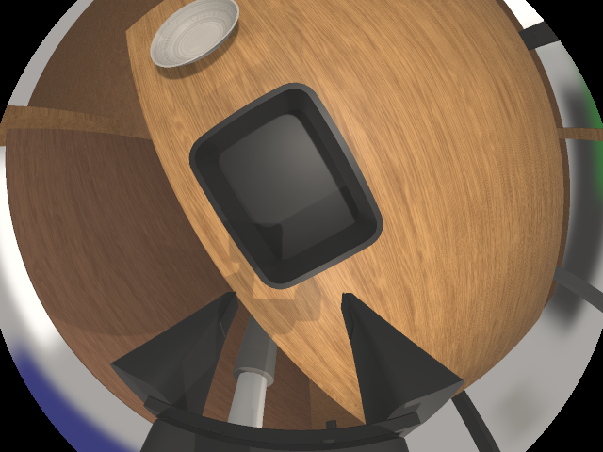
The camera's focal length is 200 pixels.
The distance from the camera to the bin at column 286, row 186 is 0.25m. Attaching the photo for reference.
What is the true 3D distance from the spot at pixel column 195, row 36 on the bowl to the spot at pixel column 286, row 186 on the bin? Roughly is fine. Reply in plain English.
I get 0.31m.
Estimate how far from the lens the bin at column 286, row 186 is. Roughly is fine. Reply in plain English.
The stated value is 0.25m.
